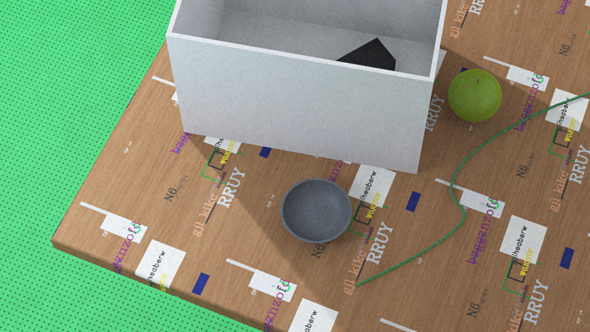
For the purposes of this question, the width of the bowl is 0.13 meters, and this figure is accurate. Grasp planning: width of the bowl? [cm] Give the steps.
Actual size ≈ 13.0 cm (as stated)
So the width is 13.0 cm.
